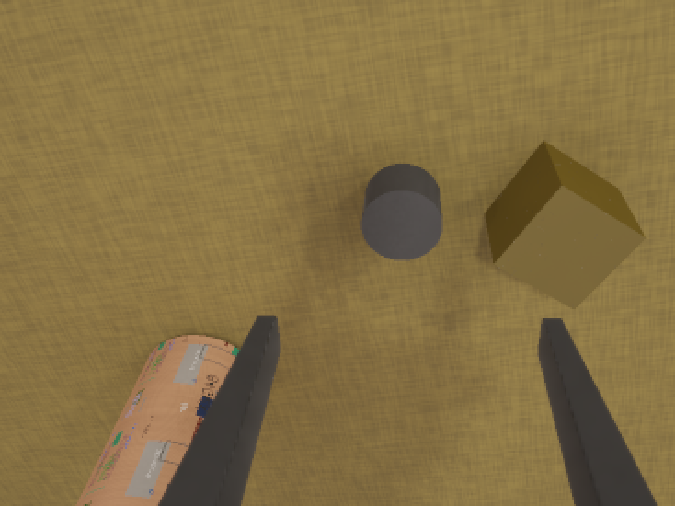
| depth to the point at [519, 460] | 0.335 meters. |
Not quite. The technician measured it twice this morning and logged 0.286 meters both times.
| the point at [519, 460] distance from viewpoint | 0.286 meters. |
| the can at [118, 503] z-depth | 0.195 meters. |
